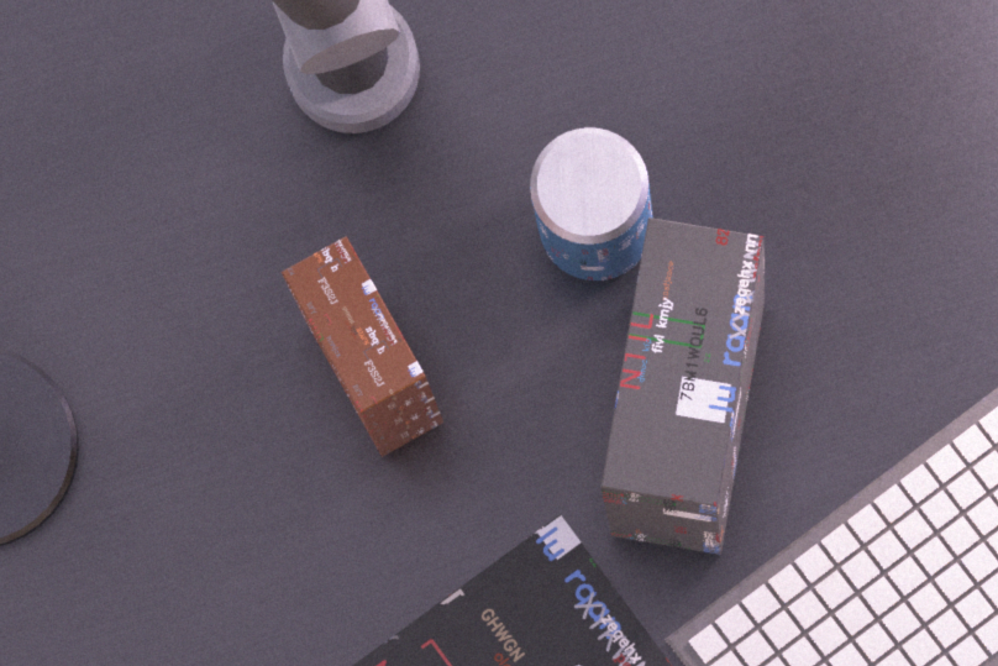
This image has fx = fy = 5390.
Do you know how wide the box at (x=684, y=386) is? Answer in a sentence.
It measures about 0.07 meters.

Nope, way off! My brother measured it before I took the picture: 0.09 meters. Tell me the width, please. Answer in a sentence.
I'll go with the given 0.09 meters.

